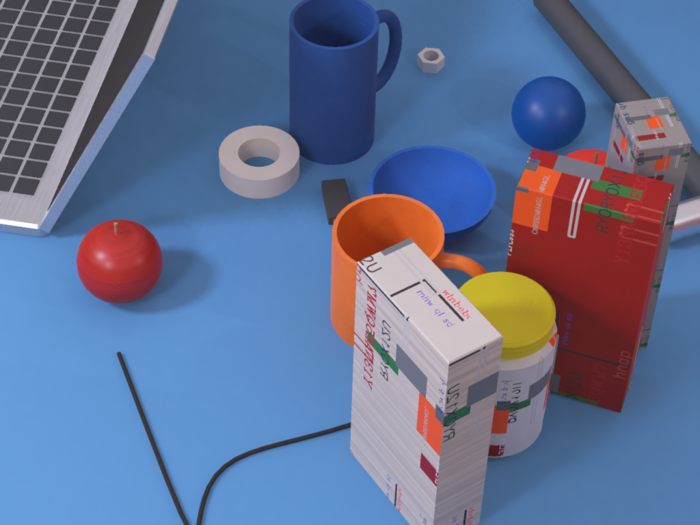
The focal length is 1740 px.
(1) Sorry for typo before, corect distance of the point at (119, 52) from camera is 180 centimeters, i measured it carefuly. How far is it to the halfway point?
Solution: 90 centimeters
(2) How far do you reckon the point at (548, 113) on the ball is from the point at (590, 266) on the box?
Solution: 33.6 centimeters
